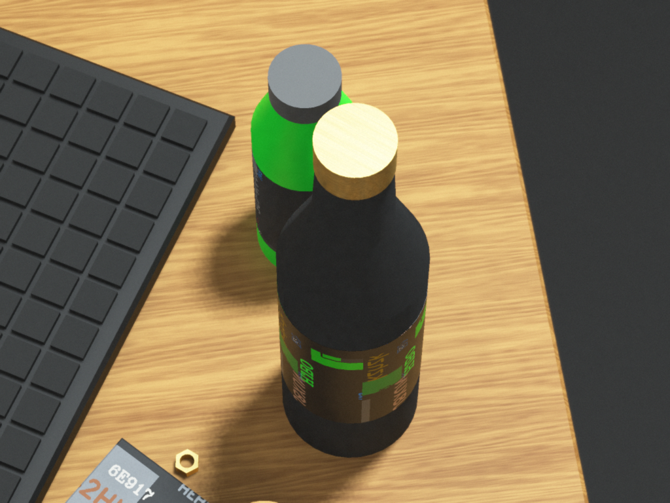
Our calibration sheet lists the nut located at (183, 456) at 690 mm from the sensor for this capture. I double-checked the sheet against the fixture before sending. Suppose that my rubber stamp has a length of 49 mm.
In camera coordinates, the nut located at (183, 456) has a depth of 690 mm.
